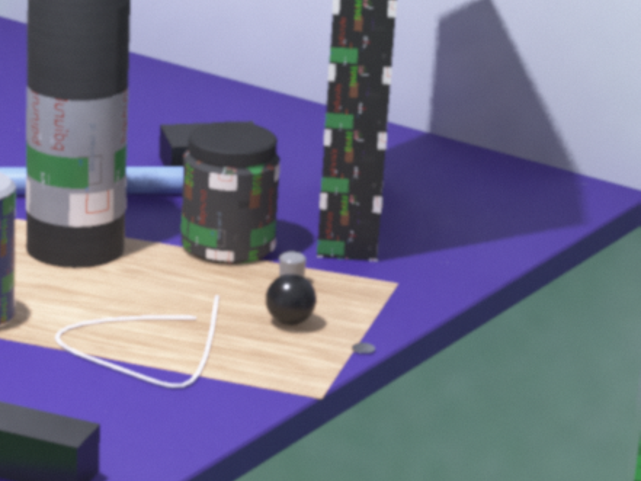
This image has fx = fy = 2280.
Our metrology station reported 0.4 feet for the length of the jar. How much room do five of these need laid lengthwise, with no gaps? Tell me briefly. That comes to 2 feet.
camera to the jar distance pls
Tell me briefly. The depth is 6.3 feet.
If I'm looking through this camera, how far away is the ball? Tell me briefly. The depth is 6 feet.
